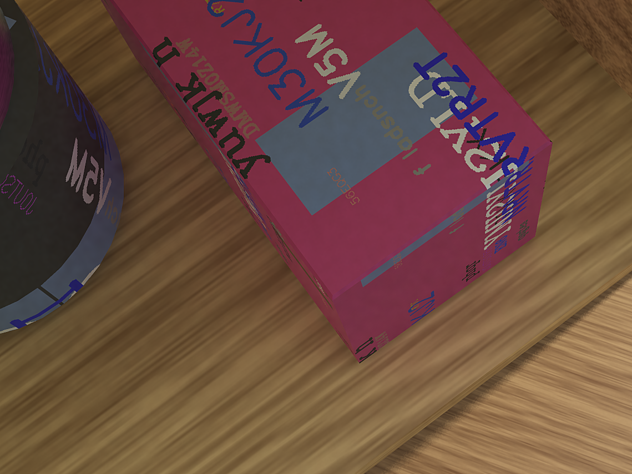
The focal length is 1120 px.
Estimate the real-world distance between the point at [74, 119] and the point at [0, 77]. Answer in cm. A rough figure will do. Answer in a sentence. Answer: The distance from the point at [74, 119] to the point at [0, 77] is 4 centimeters.
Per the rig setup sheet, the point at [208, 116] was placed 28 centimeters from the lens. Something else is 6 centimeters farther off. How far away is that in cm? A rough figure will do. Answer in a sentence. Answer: It works out to 34 centimeters.
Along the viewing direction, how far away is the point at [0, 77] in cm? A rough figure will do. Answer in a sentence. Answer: Seen from the camera, the point at [0, 77] lies at a depth of 27 centimeters.
